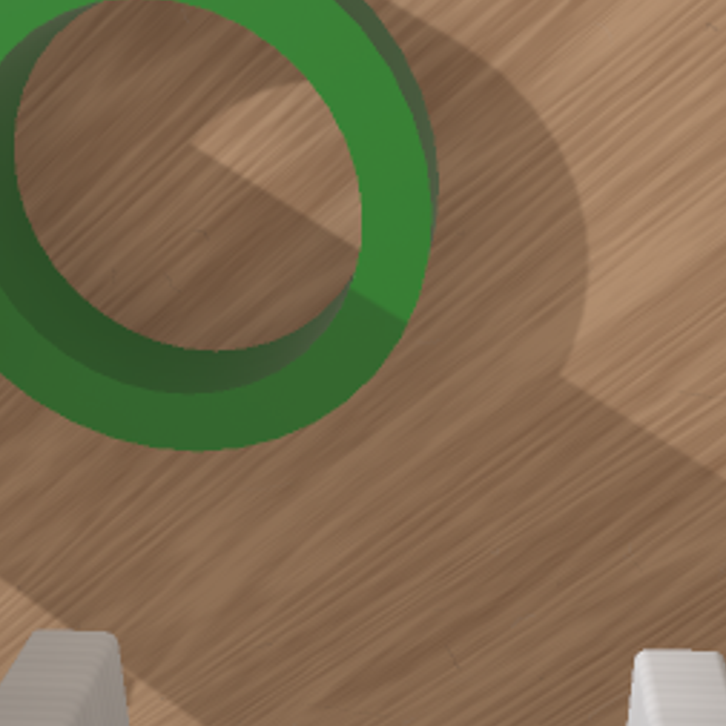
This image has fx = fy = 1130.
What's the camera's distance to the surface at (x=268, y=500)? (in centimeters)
Approx. 27 centimeters
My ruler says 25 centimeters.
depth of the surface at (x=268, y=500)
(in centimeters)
25 centimeters
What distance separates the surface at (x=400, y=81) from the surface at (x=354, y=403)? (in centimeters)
Approx. 7 centimeters
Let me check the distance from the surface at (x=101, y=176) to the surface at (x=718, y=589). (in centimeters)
Approx. 16 centimeters
